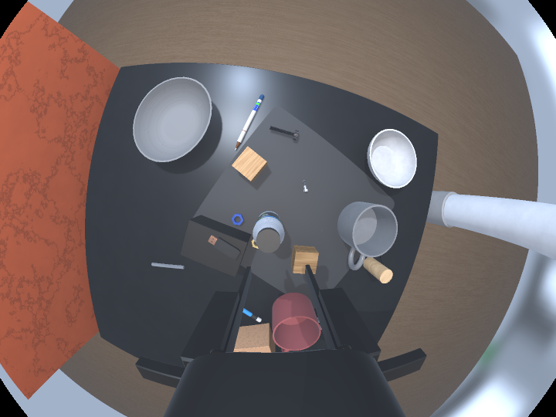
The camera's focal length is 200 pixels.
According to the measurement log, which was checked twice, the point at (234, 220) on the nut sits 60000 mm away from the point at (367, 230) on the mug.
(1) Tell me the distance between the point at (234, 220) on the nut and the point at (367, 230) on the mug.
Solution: 60000 mm can't be right. It looks like about 263 mm.
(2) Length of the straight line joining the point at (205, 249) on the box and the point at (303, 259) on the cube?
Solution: 167 mm
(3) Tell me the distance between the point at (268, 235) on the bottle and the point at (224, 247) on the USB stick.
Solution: 100 mm
